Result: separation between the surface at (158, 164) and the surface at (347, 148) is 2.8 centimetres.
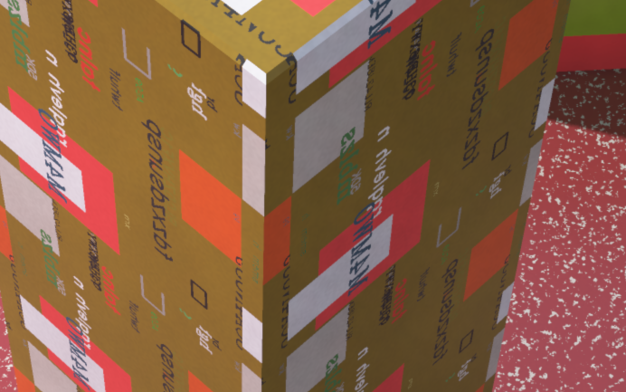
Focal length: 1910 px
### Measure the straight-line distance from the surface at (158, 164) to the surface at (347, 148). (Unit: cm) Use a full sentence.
Measured point to point, the surface at (158, 164) and the surface at (347, 148) are 2.8 cm apart.

